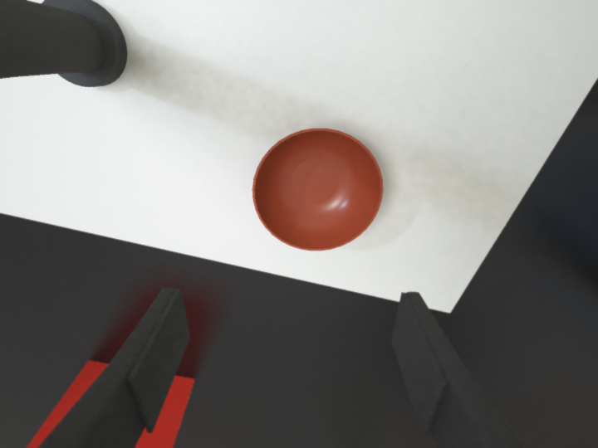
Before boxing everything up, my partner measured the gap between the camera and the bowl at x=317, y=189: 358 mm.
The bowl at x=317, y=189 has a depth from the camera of 358 mm.
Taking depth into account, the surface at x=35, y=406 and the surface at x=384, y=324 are 1671 mm apart.
